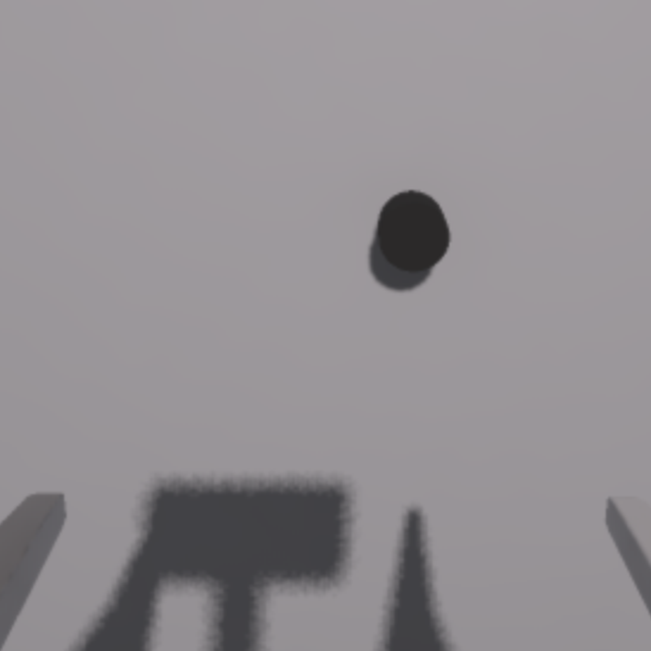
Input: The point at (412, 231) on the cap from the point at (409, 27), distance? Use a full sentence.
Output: Going straight from the point at (412, 231) on the cap to the point at (409, 27) covers 2.2 inches.
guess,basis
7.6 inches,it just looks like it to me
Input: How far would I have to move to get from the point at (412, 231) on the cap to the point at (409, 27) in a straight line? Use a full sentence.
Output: The Euclidean distance from the point at (412, 231) on the cap to the point at (409, 27) measures 2.2 inches.
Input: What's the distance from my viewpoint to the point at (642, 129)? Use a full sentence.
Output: The range from the camera to the point at (642, 129) is 8.7 inches.
